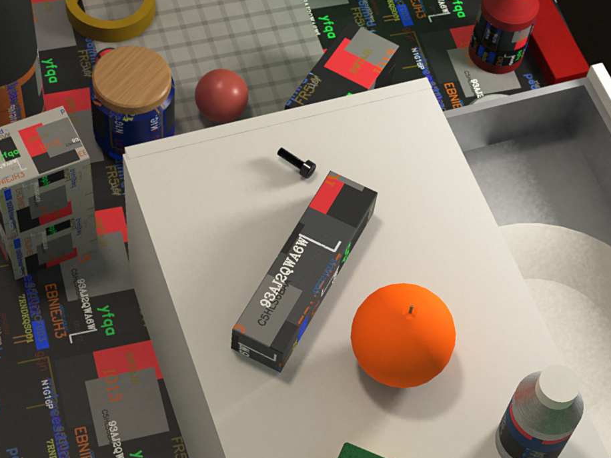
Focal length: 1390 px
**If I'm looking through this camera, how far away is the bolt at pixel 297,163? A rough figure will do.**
Roughly 47 inches from the viewpoint.

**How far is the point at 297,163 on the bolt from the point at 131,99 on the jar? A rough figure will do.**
I get 10 inches.

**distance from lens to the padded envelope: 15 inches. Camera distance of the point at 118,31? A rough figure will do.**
I'd estimate 60 inches.

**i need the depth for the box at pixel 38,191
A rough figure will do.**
About 50 inches from the camera.

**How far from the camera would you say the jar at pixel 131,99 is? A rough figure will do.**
Approximately 54 inches.

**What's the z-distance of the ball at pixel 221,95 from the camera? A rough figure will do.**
I'd say 57 inches.

